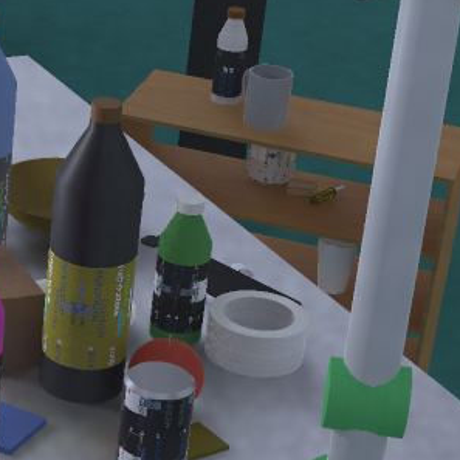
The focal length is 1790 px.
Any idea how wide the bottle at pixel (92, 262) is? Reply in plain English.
The physical width of the bottle at pixel (92, 262) comes out to 0.09 meters.
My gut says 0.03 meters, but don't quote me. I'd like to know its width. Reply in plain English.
The width of the bottle at pixel (92, 262) is 0.09 meters.
